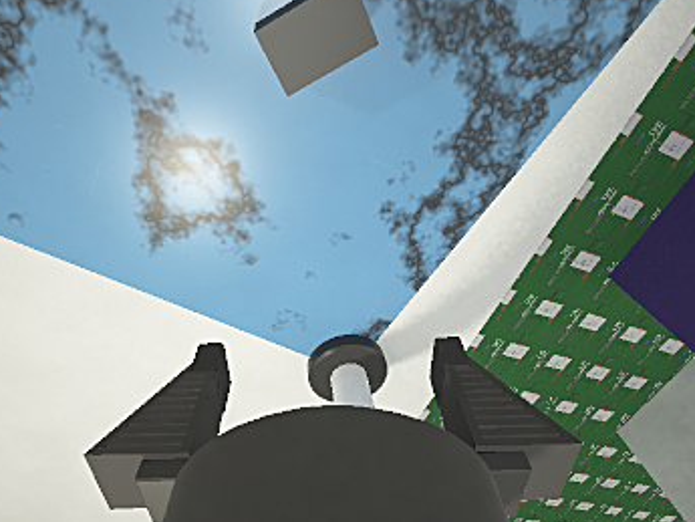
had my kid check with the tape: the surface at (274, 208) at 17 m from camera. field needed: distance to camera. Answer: About 16.7 in, going by the photo. Is 17 m a typo?
